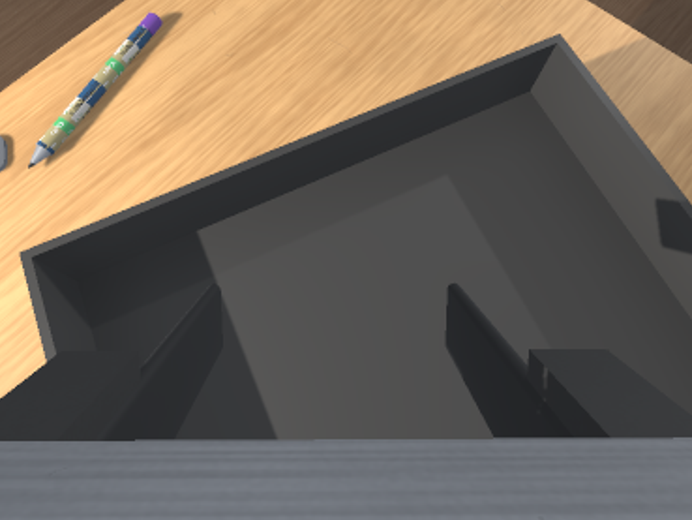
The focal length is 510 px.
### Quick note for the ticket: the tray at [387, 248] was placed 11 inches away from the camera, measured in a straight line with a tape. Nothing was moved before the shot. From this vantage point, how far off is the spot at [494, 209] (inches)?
11.3

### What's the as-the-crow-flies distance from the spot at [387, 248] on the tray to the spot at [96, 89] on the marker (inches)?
7.9

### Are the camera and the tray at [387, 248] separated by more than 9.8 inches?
Yep.

